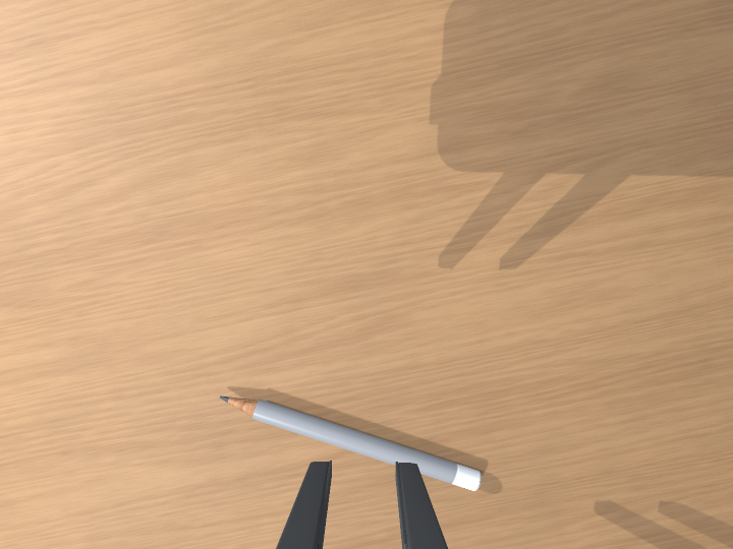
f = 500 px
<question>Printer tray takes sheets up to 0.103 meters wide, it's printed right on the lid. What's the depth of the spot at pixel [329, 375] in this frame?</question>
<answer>Around 0.208 meters.</answer>
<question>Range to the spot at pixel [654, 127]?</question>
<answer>Around 0.196 meters.</answer>
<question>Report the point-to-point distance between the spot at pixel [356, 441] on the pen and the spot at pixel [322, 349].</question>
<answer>Around 0.04 meters.</answer>
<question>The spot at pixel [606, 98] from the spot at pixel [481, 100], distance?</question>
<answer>Around 0.049 meters.</answer>
